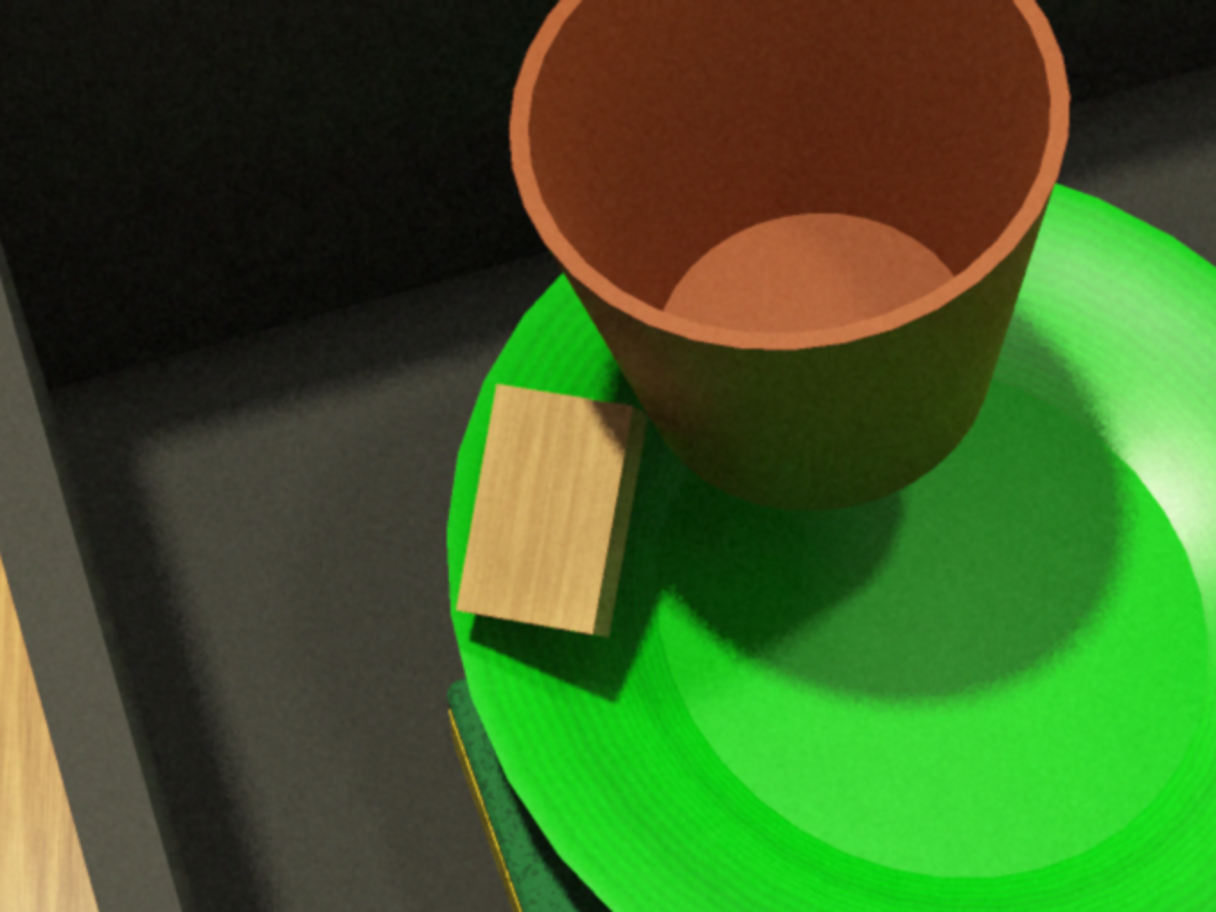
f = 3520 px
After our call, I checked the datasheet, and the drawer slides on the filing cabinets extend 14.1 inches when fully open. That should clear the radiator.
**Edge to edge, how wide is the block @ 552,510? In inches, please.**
about 1.1 inches

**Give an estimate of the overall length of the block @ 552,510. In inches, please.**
about 1.6 inches

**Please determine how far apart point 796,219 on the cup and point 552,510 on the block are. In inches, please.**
about 3.1 inches

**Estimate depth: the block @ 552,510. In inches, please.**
about 24.1 inches

